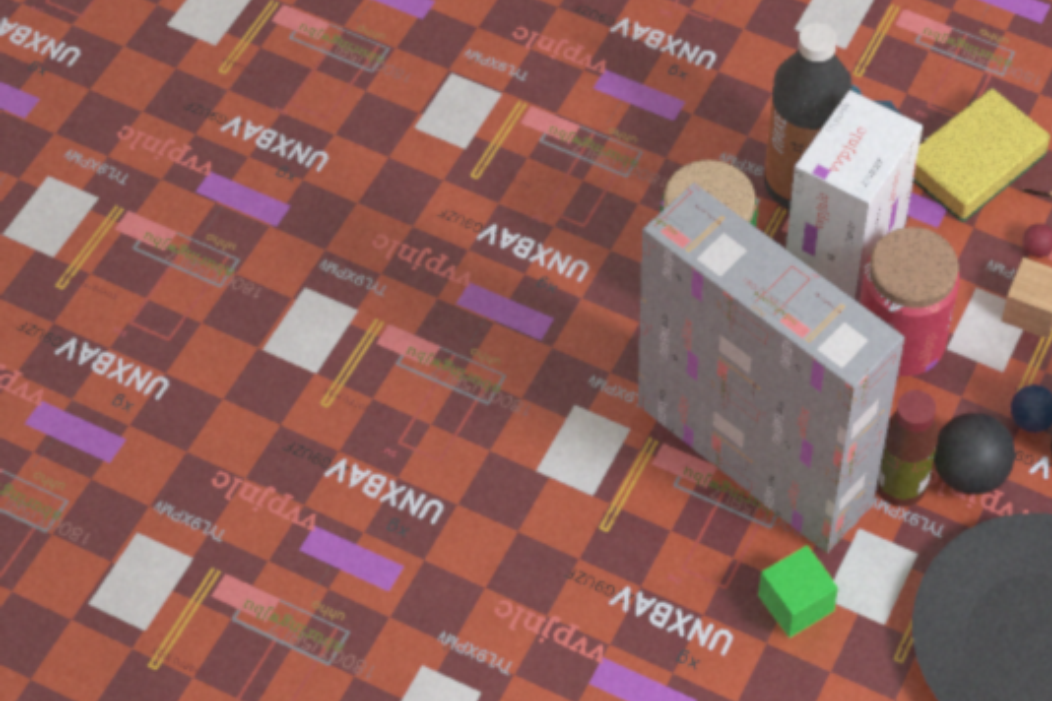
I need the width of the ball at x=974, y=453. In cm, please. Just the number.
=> 6
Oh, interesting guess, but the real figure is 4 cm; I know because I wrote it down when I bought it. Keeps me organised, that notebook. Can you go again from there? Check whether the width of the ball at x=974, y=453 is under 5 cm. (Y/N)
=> Y.
